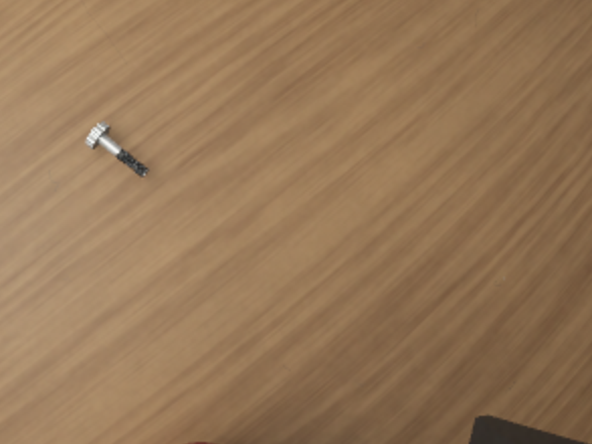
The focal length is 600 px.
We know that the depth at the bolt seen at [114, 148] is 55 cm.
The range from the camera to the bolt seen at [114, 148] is 55 cm.
